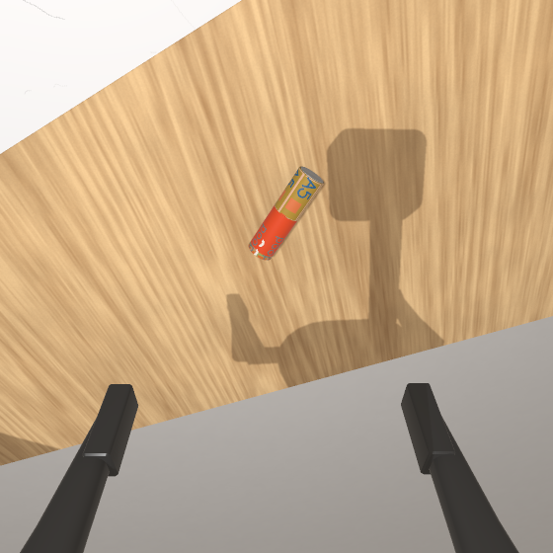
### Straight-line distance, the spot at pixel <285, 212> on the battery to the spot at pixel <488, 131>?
It's about 10.9 cm.

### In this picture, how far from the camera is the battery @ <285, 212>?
Estimated at 20.3 cm.

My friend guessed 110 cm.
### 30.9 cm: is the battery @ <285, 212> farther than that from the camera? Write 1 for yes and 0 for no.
0

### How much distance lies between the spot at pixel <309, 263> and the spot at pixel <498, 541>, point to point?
It comes to 16.7 cm.

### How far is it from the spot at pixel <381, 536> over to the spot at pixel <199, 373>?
approx 260.4 cm

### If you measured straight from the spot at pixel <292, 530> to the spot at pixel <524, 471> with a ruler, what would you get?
Roughly 122.9 cm.

